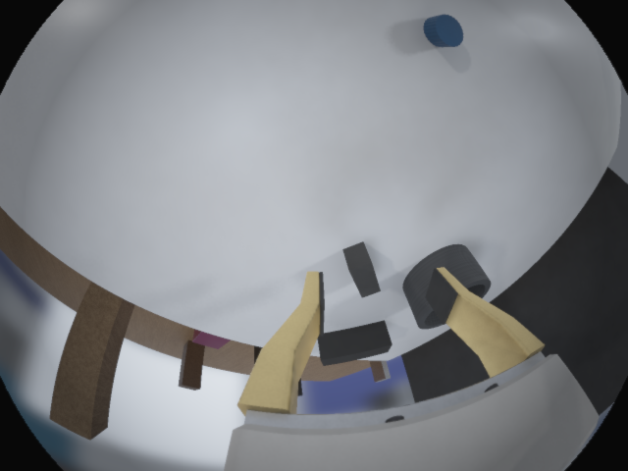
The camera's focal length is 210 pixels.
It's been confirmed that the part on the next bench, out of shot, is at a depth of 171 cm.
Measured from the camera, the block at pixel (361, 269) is 15.3 cm away.
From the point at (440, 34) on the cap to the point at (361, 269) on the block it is 16 cm.
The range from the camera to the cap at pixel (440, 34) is 6 cm.
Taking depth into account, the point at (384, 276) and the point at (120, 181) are 24.1 cm apart.
